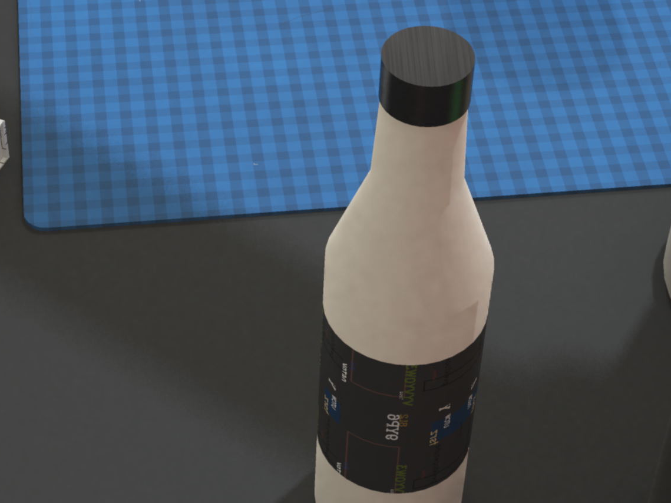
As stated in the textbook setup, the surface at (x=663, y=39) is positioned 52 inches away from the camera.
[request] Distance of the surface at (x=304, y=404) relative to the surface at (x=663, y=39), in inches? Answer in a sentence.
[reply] It comes to 16.7 inches.
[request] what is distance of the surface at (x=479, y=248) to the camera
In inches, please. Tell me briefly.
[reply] 34.6 inches.
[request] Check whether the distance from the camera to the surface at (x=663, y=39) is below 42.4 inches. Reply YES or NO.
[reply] NO
